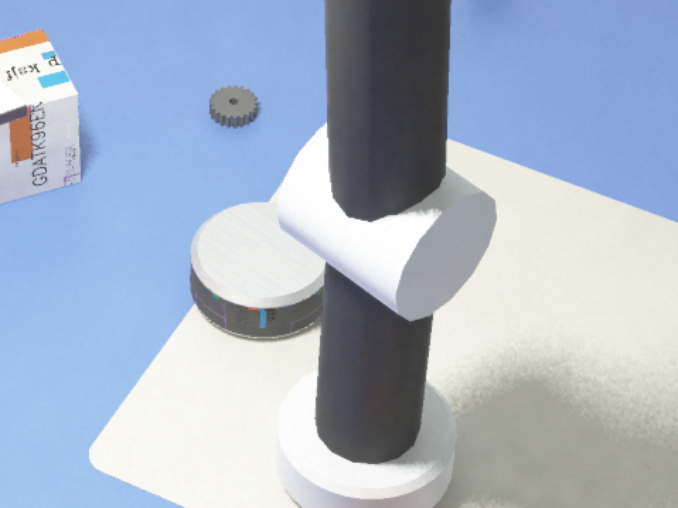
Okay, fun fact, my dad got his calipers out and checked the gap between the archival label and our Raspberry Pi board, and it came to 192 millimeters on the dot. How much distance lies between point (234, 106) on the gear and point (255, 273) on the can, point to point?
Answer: Estimated: 172 millimeters.
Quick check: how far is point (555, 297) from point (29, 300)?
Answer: That's roughly 313 millimeters.
